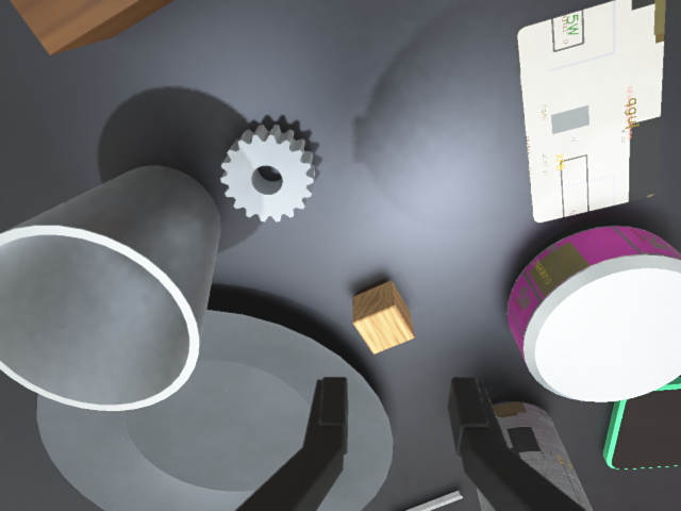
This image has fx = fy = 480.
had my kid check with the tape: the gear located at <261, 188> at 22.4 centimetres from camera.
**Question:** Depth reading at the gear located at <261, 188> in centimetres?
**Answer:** The z-distance from the camera to the gear located at <261, 188> is 22.4 centimetres.

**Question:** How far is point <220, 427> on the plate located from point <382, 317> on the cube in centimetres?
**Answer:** From point <220, 427> on the plate to point <382, 317> on the cube it is 14.8 centimetres.

